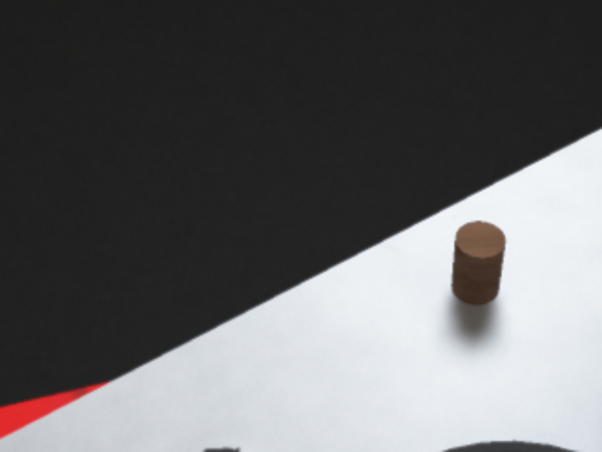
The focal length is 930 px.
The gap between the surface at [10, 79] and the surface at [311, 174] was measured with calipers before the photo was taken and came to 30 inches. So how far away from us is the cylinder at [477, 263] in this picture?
roughly 13.3 inches

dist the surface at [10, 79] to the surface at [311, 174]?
30 inches

